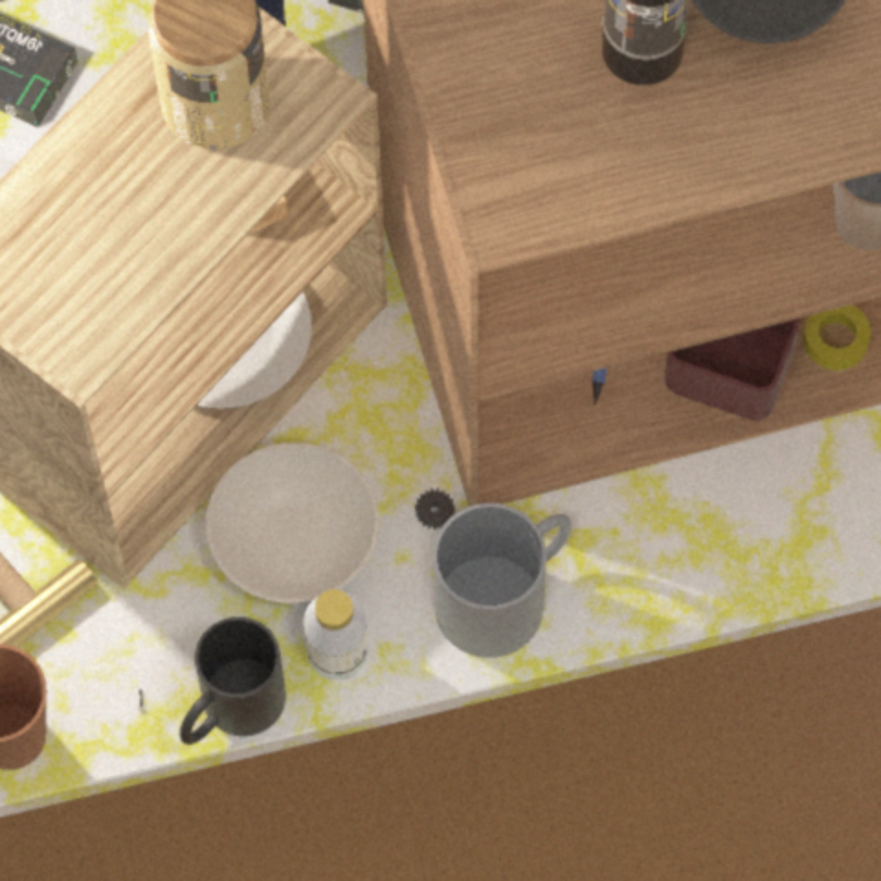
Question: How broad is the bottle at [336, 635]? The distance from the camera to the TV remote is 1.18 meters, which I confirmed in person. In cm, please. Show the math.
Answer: Depth ≈ 292.7 cm
Edges: (305, 635), (366, 635)
Span in the image = 366 - 305 = 61 px
Focal length ≈ 3710 px
Real span = depth * span in the image / focal length = 292.7 * 61 / 3710 = 4.8 cm
